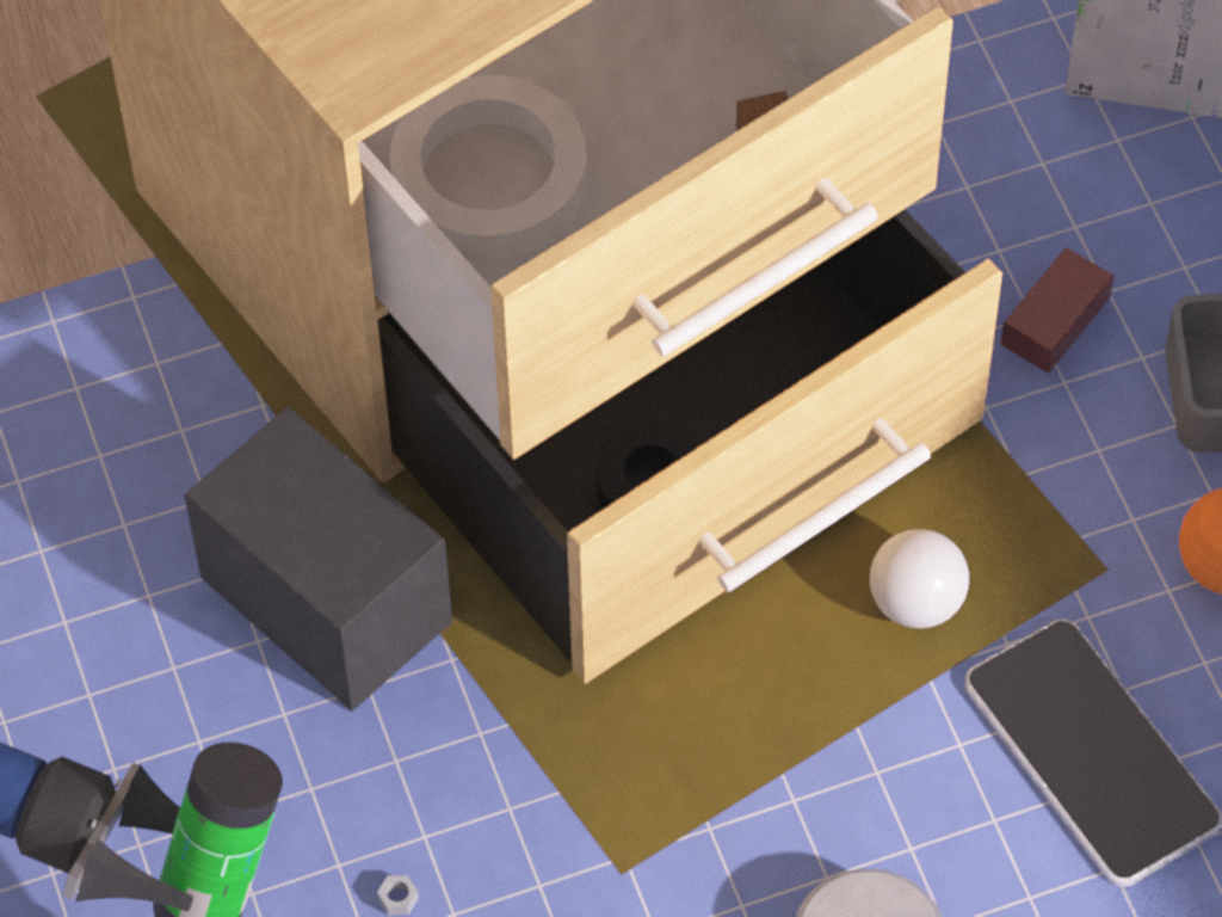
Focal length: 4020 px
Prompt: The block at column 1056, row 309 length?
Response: About 0.07 metres

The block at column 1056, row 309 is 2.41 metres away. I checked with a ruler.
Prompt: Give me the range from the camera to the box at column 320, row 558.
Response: About 2.24 metres

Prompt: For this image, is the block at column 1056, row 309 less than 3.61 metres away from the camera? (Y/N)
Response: Y

